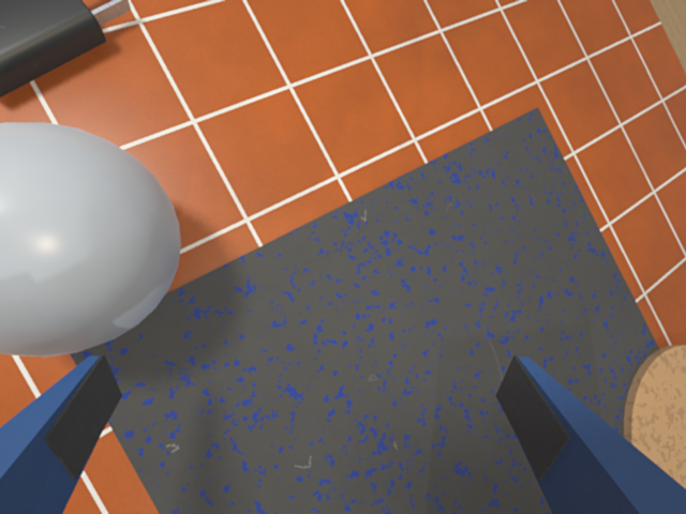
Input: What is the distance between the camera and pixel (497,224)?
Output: 19.5 centimetres
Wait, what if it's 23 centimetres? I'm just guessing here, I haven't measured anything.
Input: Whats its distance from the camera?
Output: 19.5 centimetres
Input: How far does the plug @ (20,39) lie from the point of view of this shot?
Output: 11.3 centimetres
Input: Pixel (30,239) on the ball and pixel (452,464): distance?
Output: 18.8 centimetres
